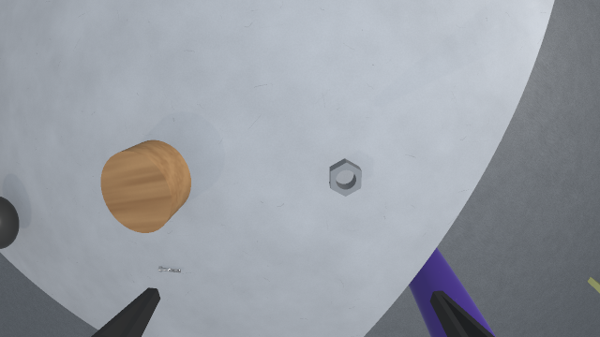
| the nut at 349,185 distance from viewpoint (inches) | 7 |
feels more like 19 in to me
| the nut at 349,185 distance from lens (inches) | 7 |
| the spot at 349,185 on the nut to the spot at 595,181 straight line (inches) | 61 |
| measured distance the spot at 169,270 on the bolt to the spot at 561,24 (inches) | 54 |
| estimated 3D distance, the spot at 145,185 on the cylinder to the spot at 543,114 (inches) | 48 |
